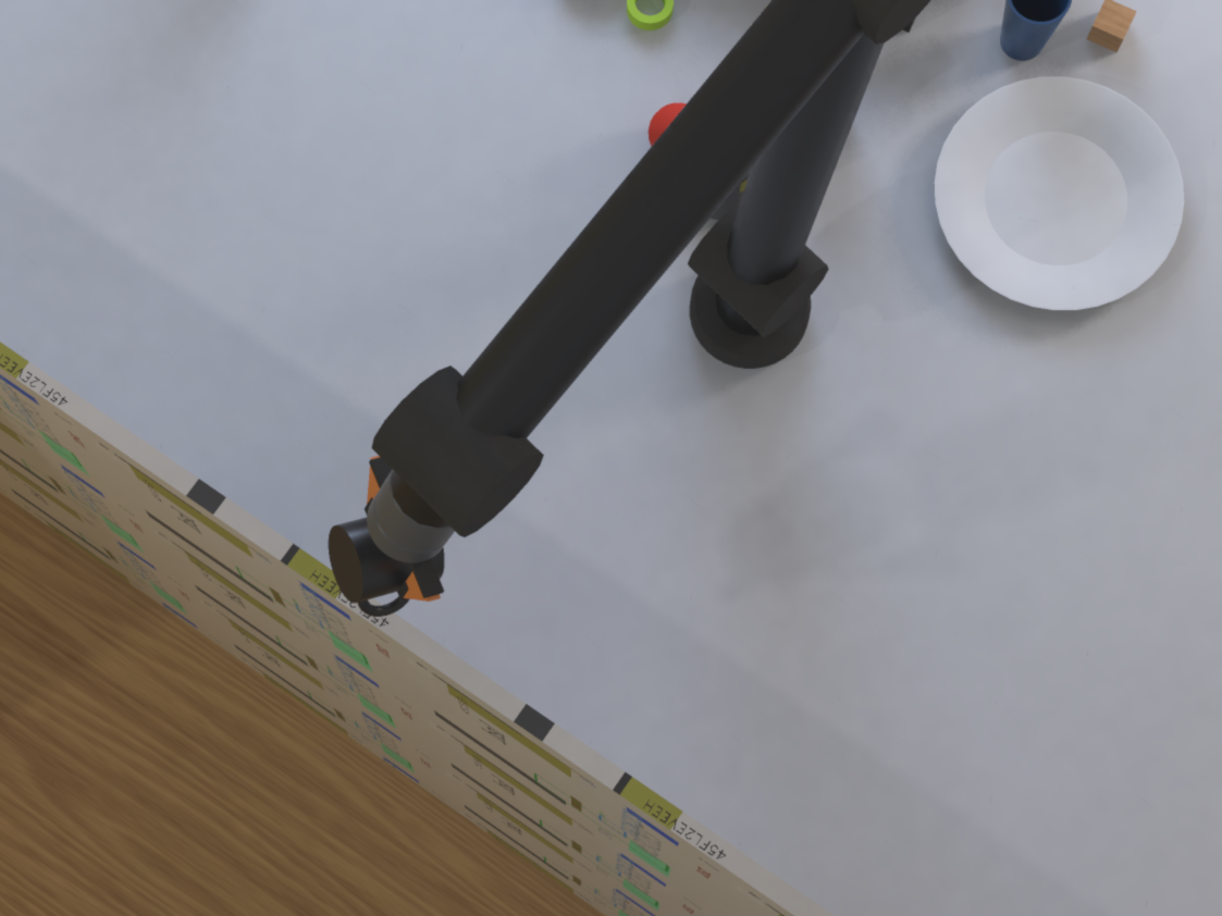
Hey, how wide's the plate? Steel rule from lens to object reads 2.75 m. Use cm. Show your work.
Depth = 275.0 cm (as stated)
Edges: (935, 193), (1183, 193)
Apparent span = 1183 − 935 = 248 px
Focal length ≈ 2690 px
Real span = depth × apparent span ÷ focal length = 275.0 × 248 ÷ 2690 = 25.4 cm
